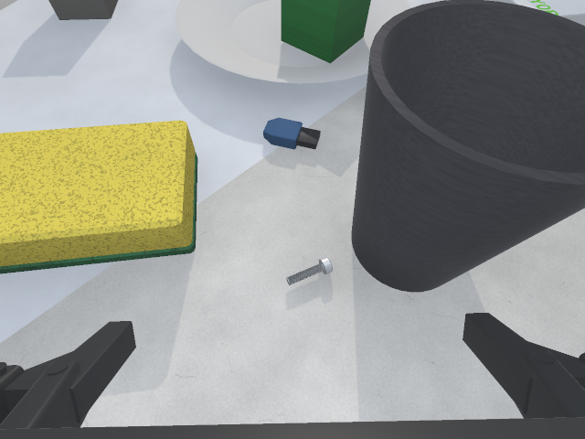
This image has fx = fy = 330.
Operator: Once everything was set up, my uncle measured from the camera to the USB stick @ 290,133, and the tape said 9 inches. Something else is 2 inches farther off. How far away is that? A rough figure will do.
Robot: 11 inches.
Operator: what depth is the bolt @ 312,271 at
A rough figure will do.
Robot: About 7 inches.
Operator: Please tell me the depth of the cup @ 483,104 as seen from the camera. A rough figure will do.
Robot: About 6 inches.
